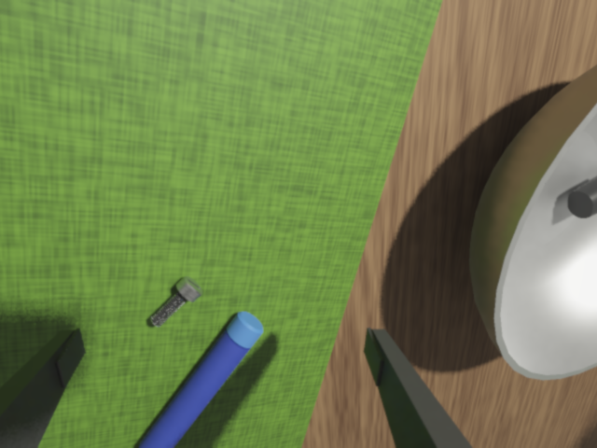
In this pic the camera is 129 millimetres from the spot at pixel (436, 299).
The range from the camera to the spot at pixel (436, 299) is 129 millimetres.
